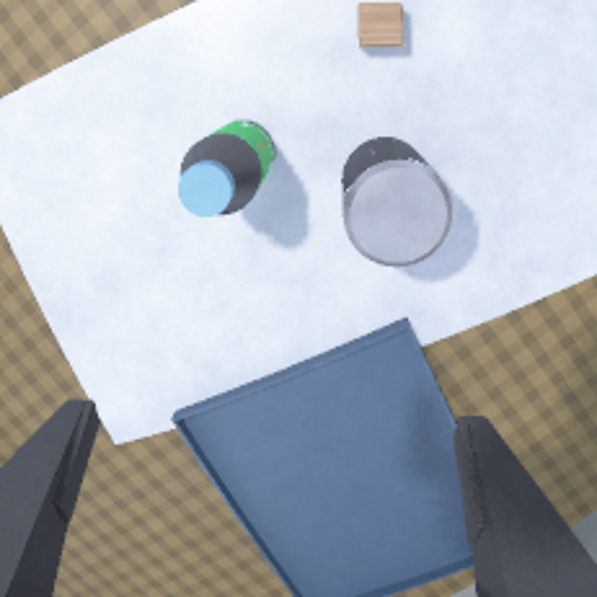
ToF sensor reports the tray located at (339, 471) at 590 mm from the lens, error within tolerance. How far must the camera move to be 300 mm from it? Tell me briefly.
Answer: Going by the figure you gave, it's 290 mm.
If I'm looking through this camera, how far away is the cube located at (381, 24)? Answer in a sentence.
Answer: The camera depth at the cube located at (381, 24) is 426 mm.
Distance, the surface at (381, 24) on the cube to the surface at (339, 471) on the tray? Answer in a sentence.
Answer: The direct distance between the surface at (381, 24) on the cube and the surface at (339, 471) on the tray works out to 386 mm.
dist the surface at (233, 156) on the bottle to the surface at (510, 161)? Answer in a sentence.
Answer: Between the surface at (233, 156) on the bottle and the surface at (510, 161), the distance is 232 mm.
